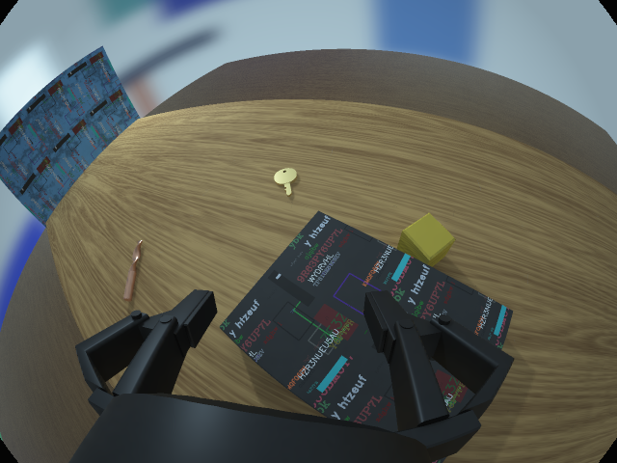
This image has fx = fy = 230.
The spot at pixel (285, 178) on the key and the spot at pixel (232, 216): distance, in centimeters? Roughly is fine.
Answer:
7 cm.
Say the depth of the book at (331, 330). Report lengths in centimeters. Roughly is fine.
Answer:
13 cm.
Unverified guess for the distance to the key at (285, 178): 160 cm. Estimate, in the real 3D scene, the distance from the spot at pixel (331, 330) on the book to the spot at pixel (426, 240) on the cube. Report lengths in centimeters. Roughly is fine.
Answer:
9 cm.
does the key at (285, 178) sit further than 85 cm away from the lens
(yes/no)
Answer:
No.
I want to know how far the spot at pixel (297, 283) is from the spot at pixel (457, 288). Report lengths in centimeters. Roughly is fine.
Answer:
11 cm.
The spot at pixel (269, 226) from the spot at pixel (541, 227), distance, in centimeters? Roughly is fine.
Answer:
30 cm.
